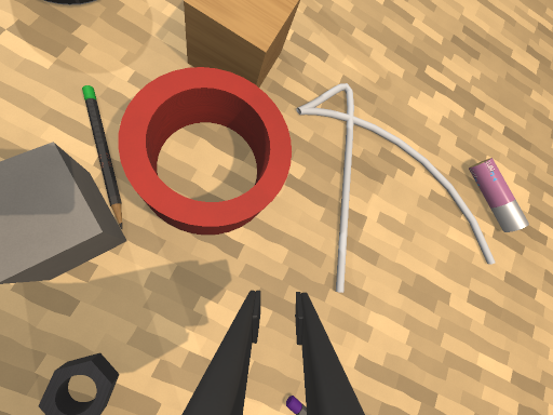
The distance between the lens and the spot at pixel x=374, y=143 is 10.7 inches.
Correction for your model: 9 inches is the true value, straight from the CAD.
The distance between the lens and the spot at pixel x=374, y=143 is 9 inches.
